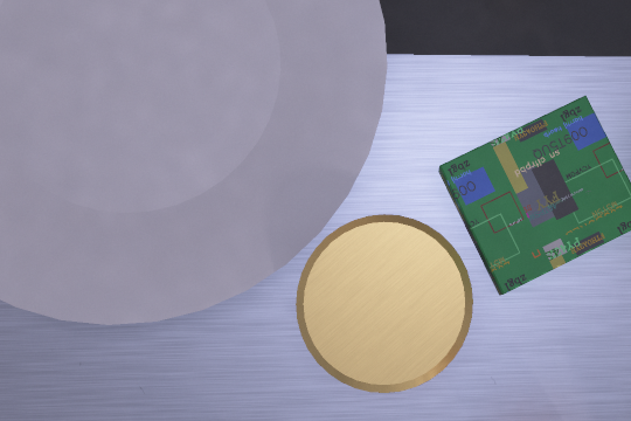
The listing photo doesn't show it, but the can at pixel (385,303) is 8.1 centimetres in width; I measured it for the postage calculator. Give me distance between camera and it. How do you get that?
Actual span ≈ 8.1 cm (from the question)
Edges: (321, 366), (447, 240)
Span in pixels = sqrt((447 - 321)^2 + (366 - 240)^2) = 178 px
Focal length ≈ 1060 px
Depth = focal length * actual span / span in pixels = 1060 * 8.1 / 178 = 48.2 cm
